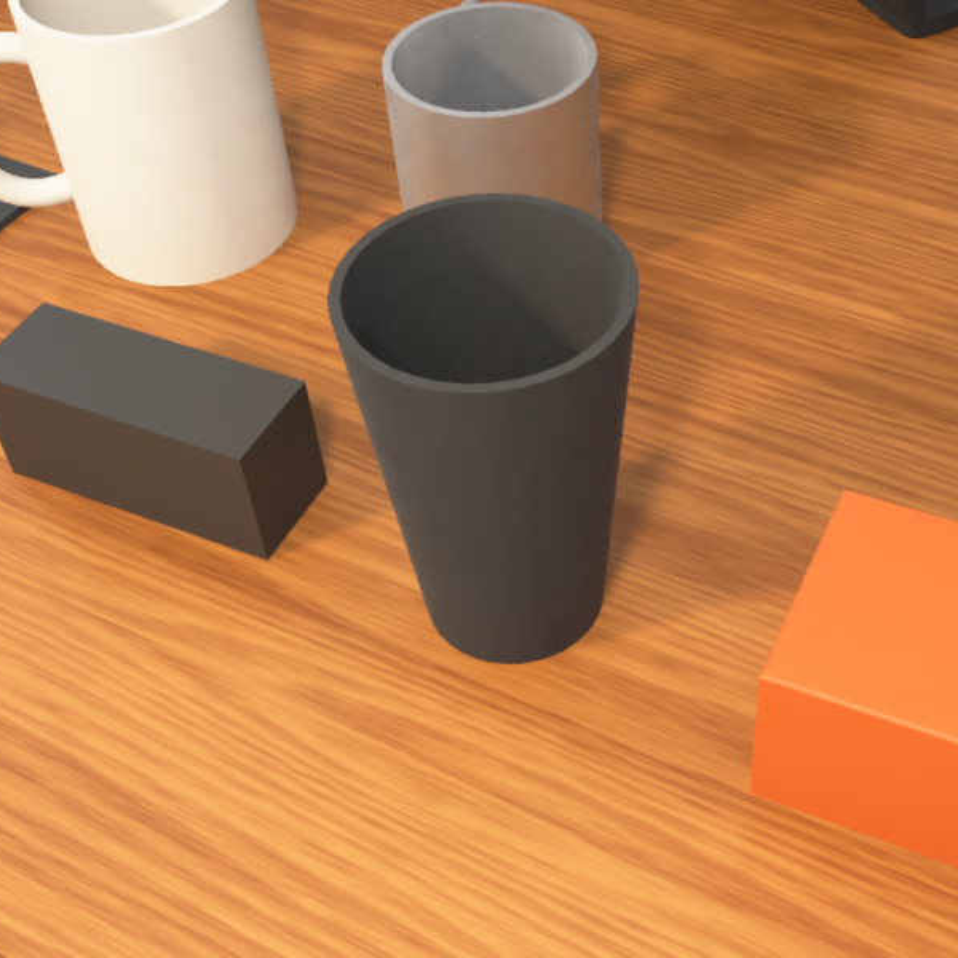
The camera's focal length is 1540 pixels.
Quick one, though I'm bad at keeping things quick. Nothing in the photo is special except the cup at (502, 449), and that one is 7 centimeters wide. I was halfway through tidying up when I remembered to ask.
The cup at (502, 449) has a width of 7 centimeters.
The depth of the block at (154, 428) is 47 centimeters.
